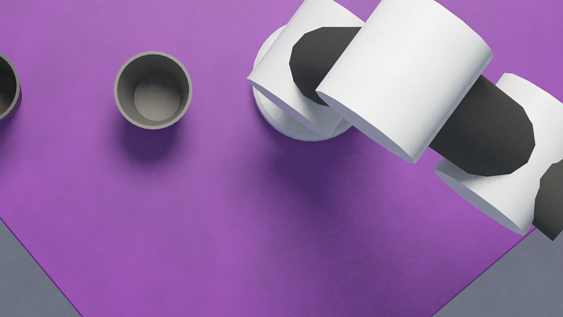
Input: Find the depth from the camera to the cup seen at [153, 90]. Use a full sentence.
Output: The cup seen at [153, 90] has a depth from the camera of 1.73 metres.
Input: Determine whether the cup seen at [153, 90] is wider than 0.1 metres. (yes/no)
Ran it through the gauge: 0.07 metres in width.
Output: no
